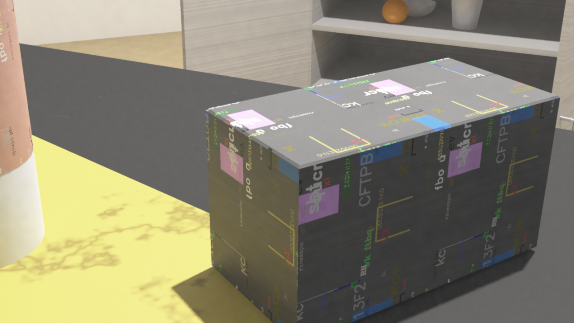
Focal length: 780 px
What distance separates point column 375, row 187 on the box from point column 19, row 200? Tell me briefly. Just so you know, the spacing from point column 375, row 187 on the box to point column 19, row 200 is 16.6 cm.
From what you told me, 16.6 cm.

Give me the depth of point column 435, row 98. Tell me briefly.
The camera is 34 cm from point column 435, row 98.

